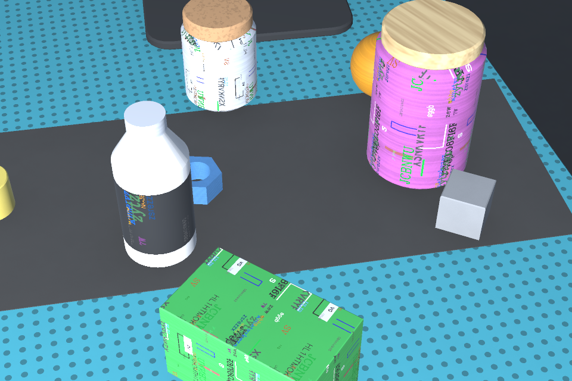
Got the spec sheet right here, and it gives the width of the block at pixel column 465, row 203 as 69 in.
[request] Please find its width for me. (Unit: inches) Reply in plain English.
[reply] 69 in can't be right. It looks like about 1.6 in.
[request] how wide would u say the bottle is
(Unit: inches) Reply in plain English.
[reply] Looks like 2.2 in.
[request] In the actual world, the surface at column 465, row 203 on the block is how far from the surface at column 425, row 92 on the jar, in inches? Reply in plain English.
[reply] Estimated: 3.7 in.
